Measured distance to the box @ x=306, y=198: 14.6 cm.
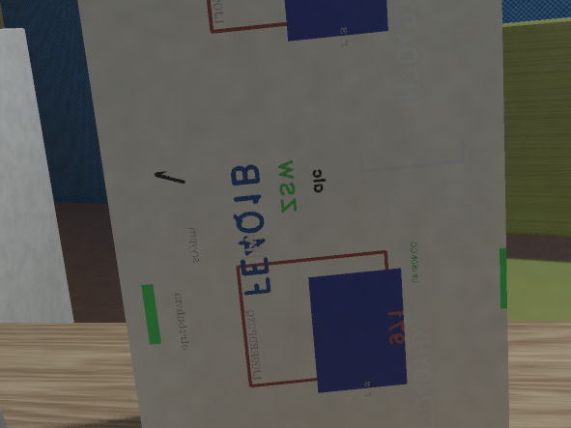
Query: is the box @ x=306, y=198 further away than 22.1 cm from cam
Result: no
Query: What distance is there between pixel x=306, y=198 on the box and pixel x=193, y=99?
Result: ~3 cm
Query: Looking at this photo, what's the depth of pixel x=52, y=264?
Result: ~175.9 cm
